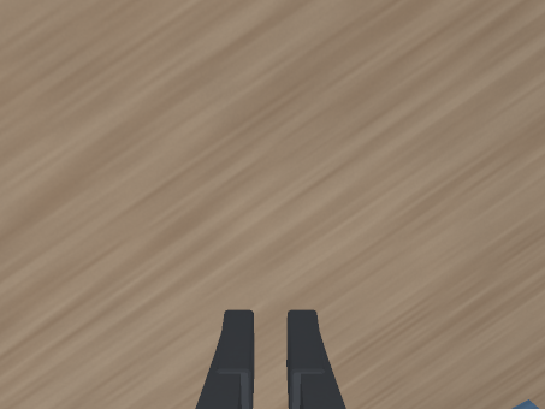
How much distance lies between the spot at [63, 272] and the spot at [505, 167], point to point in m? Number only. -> 0.137
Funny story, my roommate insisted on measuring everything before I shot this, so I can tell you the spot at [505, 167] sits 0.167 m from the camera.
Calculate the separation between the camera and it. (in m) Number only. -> 0.167
